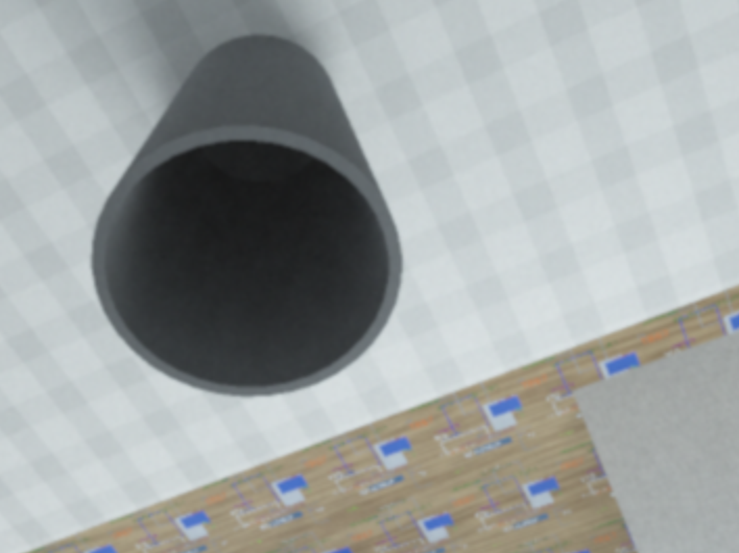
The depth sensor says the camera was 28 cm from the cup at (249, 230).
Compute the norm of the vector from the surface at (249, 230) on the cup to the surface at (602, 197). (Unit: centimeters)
about 11.6 cm
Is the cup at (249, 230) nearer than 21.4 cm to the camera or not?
no
